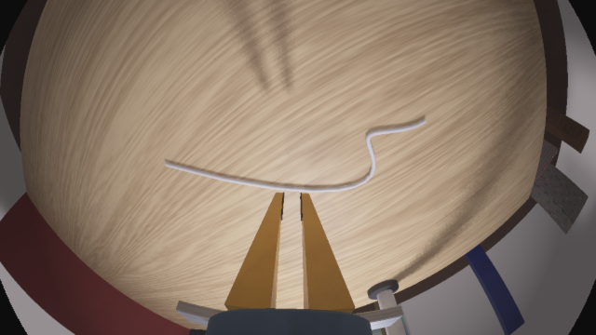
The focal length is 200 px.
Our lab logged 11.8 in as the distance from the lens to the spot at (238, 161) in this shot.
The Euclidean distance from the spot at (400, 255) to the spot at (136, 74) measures 28.2 in.
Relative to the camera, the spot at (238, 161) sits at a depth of 11.8 in.
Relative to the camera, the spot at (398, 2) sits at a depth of 7.2 in.
